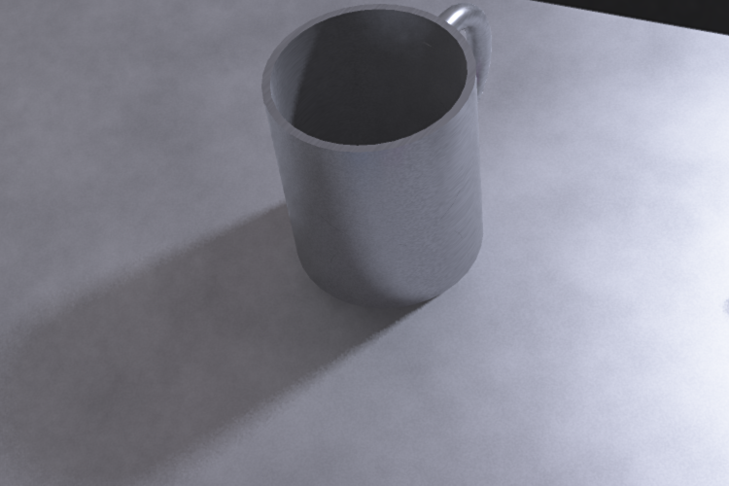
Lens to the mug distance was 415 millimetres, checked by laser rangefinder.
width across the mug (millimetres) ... 72
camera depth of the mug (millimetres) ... 415
